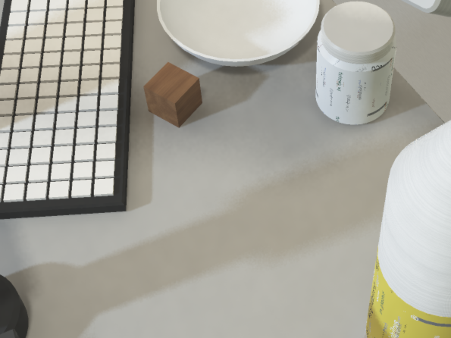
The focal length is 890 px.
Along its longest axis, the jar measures 11.4 cm.
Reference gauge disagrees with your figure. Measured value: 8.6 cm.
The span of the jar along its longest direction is 8.6 cm.
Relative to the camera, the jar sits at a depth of 57.8 cm.
